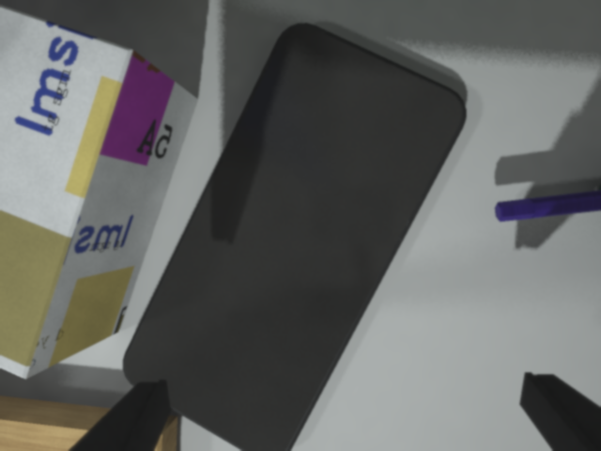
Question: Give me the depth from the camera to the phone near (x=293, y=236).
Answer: 5.6 in

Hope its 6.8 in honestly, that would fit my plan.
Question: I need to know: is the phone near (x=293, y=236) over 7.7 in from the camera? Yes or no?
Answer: No

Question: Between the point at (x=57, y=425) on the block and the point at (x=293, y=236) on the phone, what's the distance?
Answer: 4.3 in

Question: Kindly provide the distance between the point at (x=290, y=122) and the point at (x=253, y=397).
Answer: 3.9 in

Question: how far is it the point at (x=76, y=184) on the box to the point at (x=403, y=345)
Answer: 4.6 in

